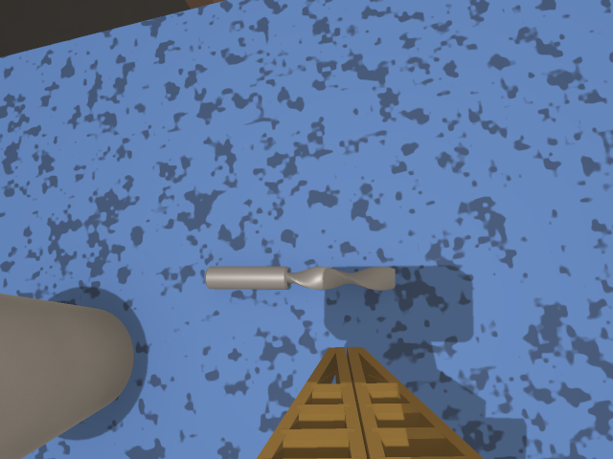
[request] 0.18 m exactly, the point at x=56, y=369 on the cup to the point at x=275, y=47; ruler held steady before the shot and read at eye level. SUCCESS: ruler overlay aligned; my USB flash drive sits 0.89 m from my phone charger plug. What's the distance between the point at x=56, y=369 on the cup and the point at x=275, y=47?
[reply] 0.18 m
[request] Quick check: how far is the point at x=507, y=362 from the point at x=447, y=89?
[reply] 0.129 m
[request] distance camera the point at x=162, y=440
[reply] 0.198 m
